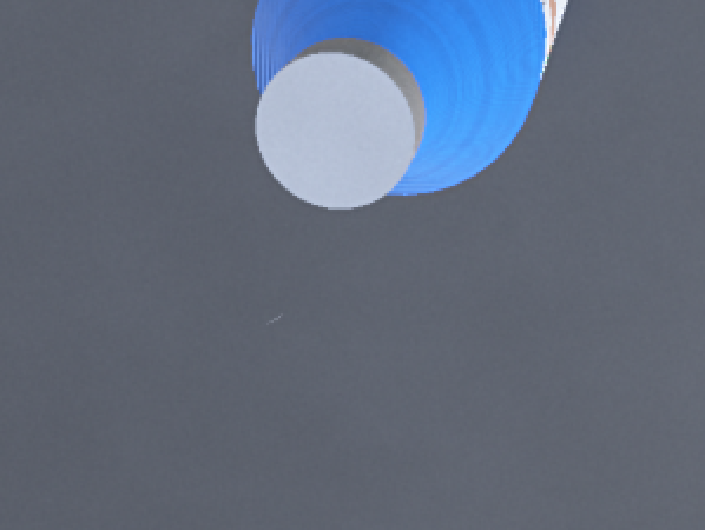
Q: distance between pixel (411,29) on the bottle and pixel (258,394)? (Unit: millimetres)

Approximately 264 millimeters.

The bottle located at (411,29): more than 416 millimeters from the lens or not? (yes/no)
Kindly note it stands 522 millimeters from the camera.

Yes.

